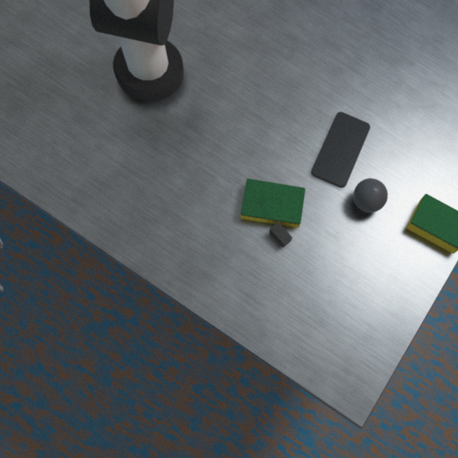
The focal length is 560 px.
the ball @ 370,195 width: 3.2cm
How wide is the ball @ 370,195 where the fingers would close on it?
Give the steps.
Real span ≈ 3.2 cm, as given
Answer: 3.2 cm
